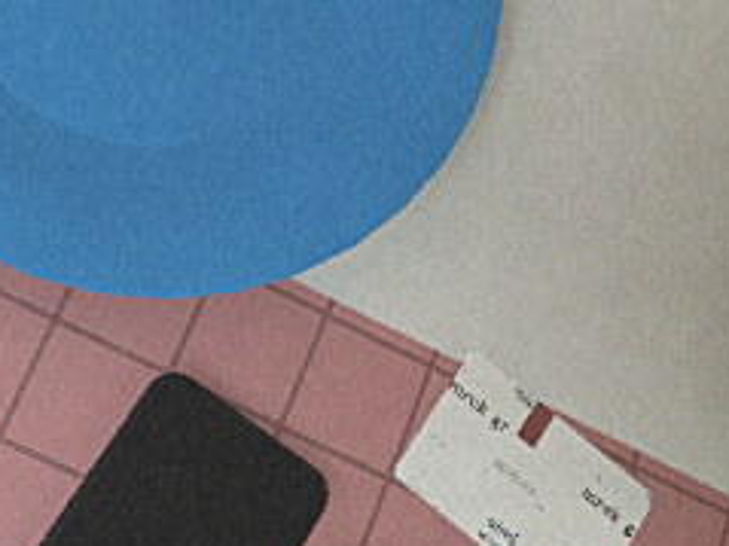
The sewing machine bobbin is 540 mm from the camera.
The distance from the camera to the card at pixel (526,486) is 440 mm.
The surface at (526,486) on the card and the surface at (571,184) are 113 mm apart.
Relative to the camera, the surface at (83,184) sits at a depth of 389 mm.
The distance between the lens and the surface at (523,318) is 450 mm.
